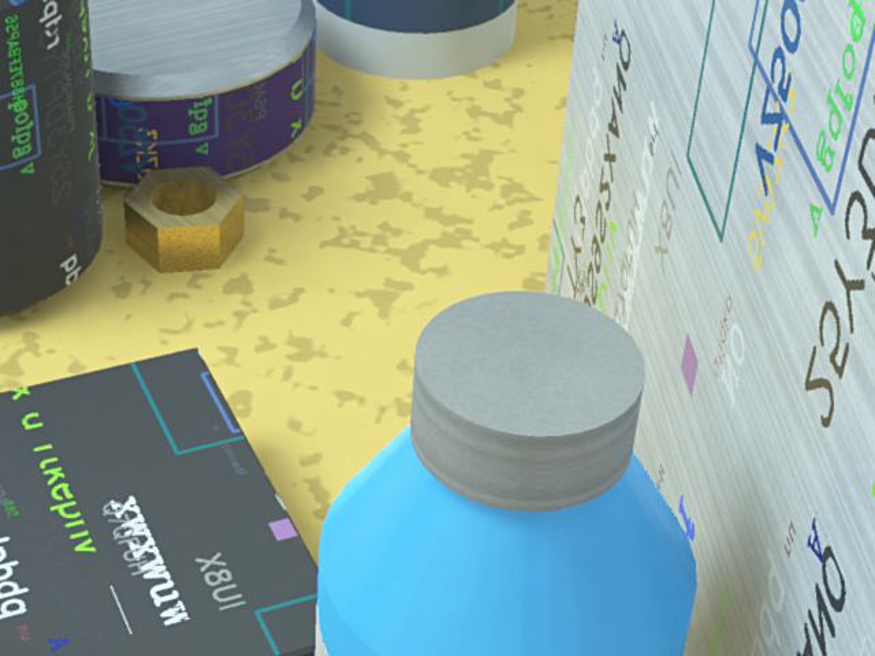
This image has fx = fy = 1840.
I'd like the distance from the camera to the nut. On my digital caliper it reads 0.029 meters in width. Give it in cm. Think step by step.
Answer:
True span ≈ 2.9 cm, as given
Endpoints: (125, 223), (242, 215)
Span in the image = √((242 − 125)² + (223 − 215)²) = 117 px
Depth = focal length × true span ÷ span in the image = 1840 × 2.9 ÷ 117 = 45.6 cm
